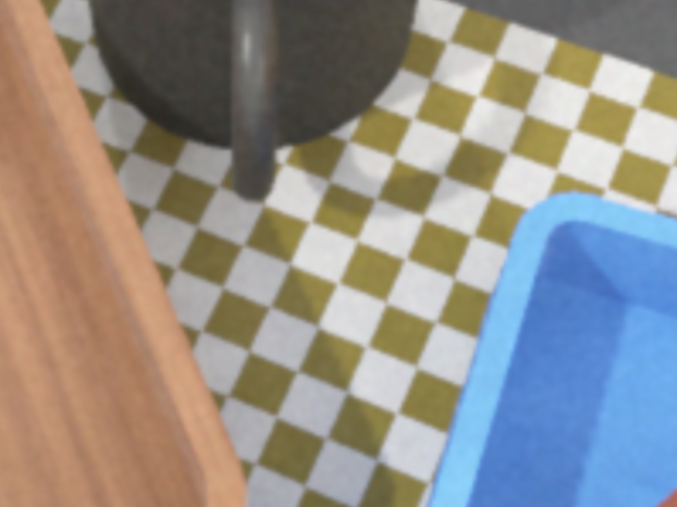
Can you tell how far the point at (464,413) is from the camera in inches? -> Approx. 13 inches
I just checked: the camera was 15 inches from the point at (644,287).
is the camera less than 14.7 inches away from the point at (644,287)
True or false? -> False
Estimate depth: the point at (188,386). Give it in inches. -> Approx. 13.1 inches
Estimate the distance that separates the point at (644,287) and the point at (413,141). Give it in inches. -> Approx. 2.8 inches
